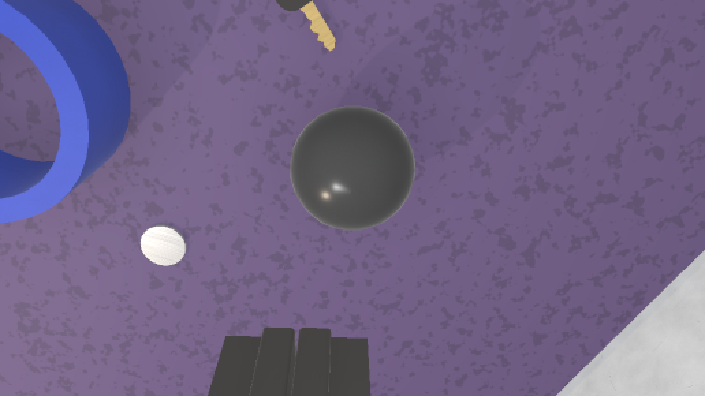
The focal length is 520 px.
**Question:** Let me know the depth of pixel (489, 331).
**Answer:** approximately 31.4 cm

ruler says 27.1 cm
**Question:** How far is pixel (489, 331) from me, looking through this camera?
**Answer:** 27.1 cm

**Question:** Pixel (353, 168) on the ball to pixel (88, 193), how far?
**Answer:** approximately 13.1 cm

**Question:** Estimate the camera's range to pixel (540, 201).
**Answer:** approximately 24.2 cm

